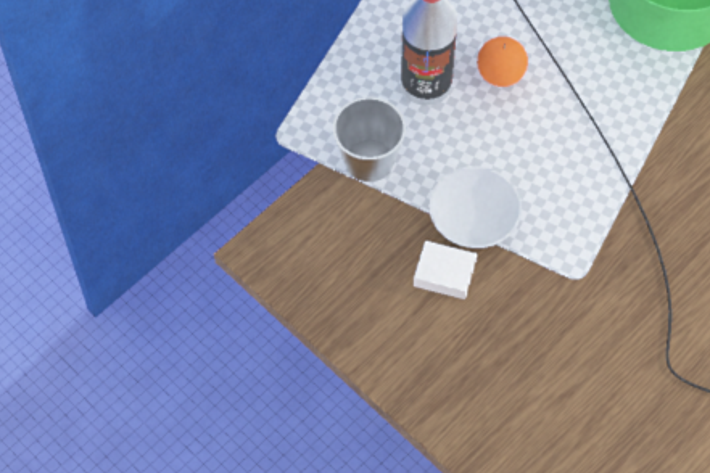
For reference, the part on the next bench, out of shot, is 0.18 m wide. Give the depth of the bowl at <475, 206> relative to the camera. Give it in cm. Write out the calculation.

Physical span ~ 11.1 cm
Endpoints: (430, 206), (520, 206)
Span in pixels = 520 - 430 = 90 px
Focal length ~ 1710 px
Distance = focal length * physical span / span in pixels = 1710 * 11.1 / 90 = 210.9 cm
